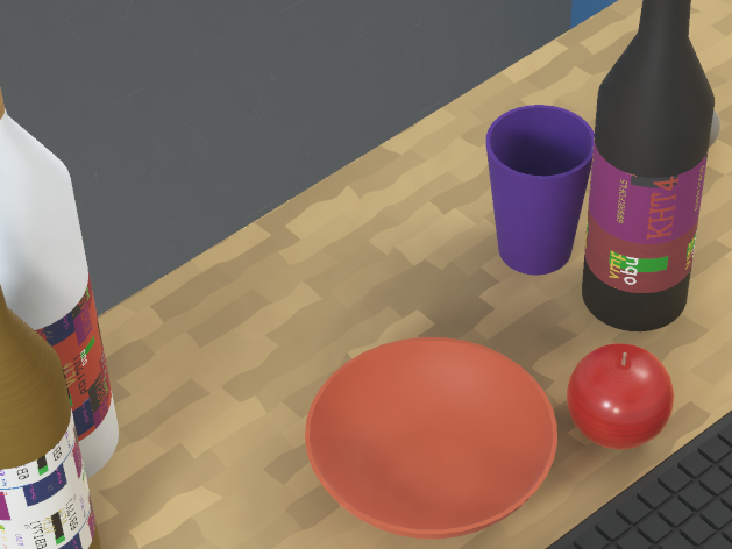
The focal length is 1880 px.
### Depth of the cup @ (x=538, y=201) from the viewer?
131.2 centimeters

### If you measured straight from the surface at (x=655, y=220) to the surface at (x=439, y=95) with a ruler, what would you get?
158.5 centimeters

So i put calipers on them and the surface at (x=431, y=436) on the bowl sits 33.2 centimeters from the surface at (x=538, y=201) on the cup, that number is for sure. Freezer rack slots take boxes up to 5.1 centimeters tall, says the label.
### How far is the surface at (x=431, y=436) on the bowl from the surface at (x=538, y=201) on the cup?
33.2 centimeters

